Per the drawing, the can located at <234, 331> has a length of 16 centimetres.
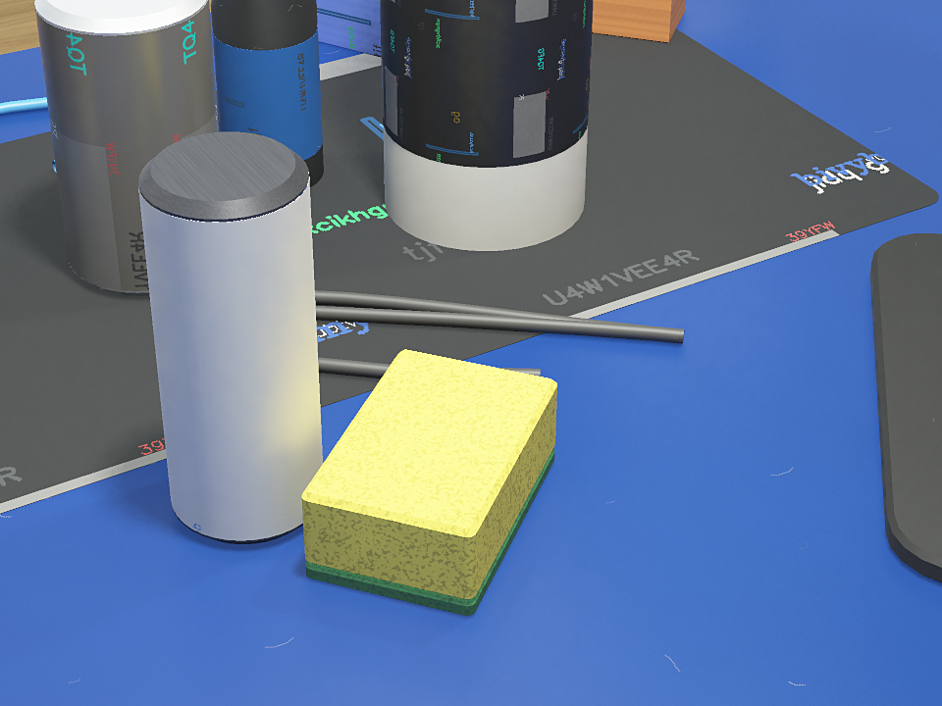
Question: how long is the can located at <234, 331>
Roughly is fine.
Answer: 16 centimetres end to end.

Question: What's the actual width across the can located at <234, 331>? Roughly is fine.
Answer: 6 centimetres wide.

